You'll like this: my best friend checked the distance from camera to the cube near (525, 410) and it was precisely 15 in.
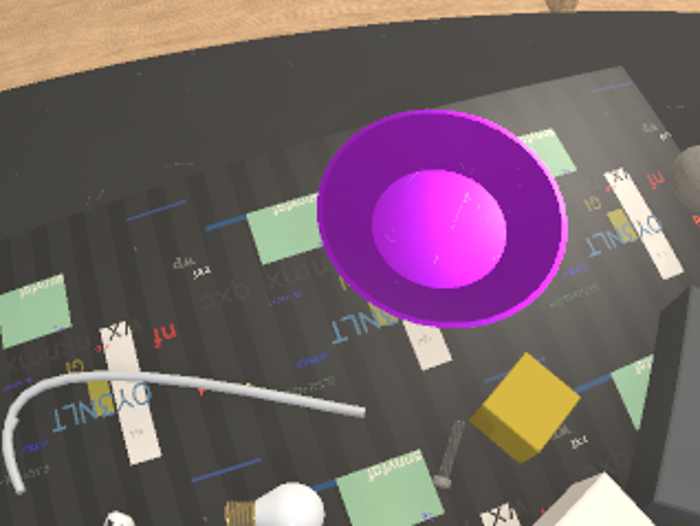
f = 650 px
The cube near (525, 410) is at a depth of 15 in.
